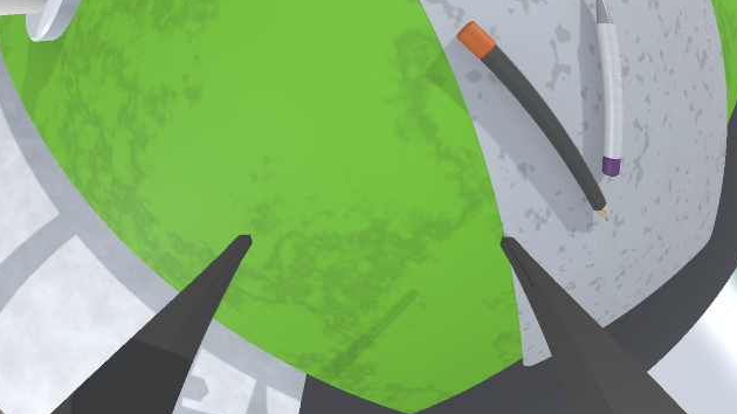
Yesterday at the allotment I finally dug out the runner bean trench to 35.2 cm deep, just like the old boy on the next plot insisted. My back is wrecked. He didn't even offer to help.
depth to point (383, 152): 12.2 cm
